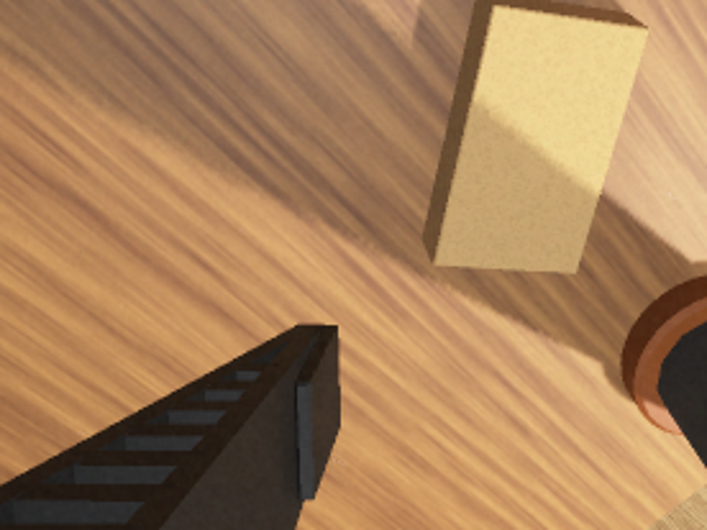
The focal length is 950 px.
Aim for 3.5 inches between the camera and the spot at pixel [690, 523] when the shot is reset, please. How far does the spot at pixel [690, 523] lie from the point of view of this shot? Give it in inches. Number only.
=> 78.7
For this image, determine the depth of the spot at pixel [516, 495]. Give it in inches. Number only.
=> 20.7
